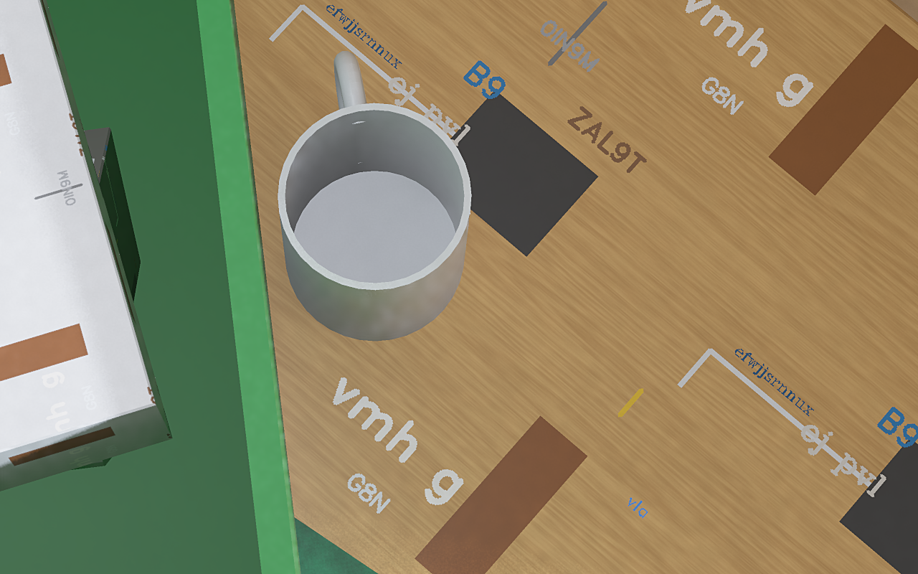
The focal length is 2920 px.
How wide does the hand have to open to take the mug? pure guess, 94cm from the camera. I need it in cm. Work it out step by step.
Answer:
Distance ≈ 123.3 cm
Opposite edges: (284, 163), (464, 251)
Apparent size = √((464 − 284)² + (251 − 163)²) = 200 px
Real size = distance × apparent size / focal length = 123.3 × 200 / 2920 = 8.4 cm
